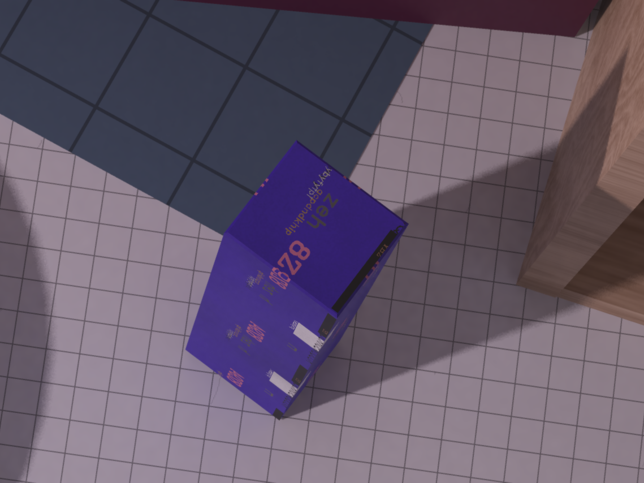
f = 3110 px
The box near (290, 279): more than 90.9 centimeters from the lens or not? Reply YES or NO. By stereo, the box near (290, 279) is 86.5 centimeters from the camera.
NO
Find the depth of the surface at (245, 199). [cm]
105.4
